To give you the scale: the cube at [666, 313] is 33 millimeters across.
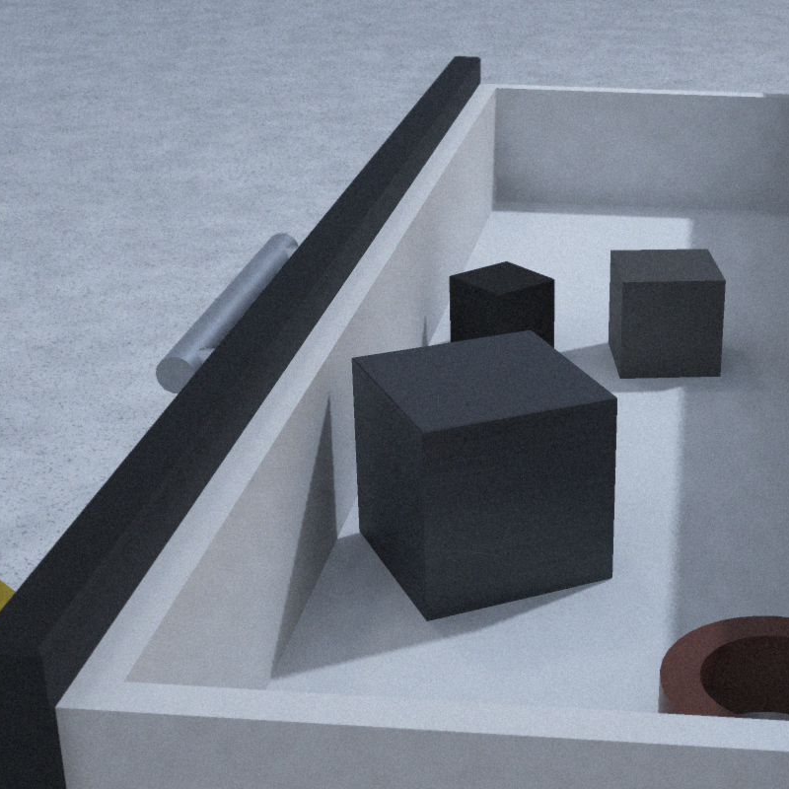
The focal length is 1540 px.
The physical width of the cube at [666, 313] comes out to 33 millimeters.
